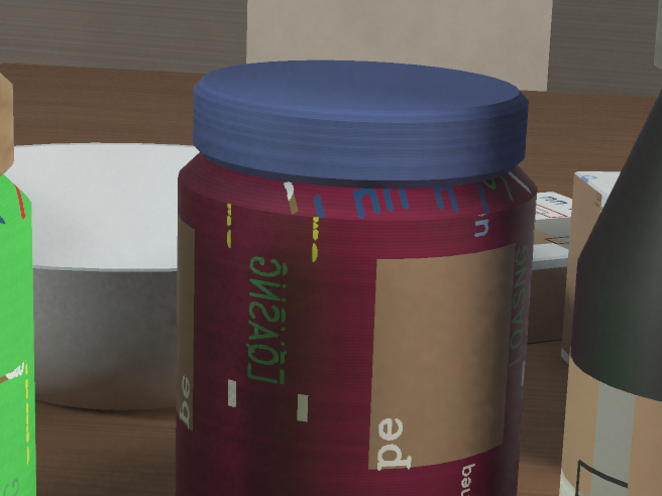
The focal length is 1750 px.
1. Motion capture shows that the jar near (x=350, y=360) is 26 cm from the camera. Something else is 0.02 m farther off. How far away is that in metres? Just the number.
0.28
